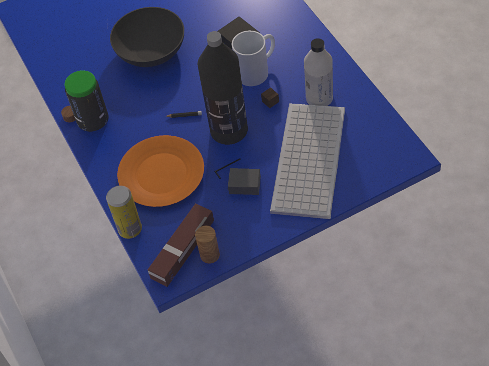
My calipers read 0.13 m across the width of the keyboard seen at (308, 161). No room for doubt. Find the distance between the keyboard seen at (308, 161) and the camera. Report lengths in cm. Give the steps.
Real size = 13.0 cm (your figure)
Edge pixels: (279, 156), (337, 164)
Apparent size = √((337 - 279)² + (164 - 156)²) = 59 px
Focal length ≈ 960 px
Distance = focal length · real size / apparent size = 960 · 13.0 / 59 = 211.5 cm
